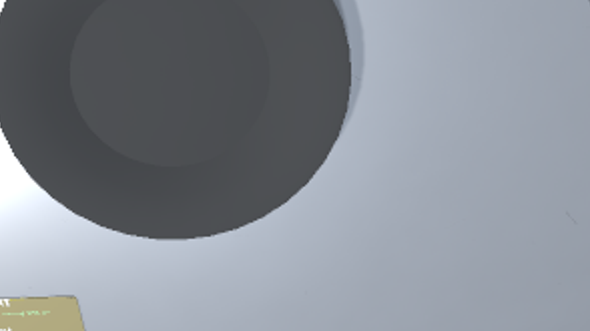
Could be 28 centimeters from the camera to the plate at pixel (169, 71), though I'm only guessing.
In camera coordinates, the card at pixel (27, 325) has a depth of 39.1 centimeters.
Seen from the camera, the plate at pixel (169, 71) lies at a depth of 32 centimeters.
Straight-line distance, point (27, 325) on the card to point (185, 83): 20.9 centimeters.
